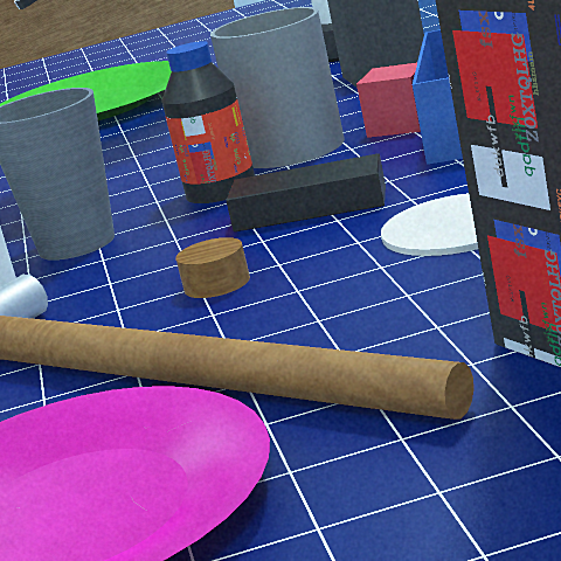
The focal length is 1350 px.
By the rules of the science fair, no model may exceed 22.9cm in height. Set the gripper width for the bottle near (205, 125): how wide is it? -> 5.1cm
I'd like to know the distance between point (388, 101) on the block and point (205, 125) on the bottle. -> 15.5cm
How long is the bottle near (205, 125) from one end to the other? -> 11.2cm
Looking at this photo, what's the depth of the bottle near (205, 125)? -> 94.5cm
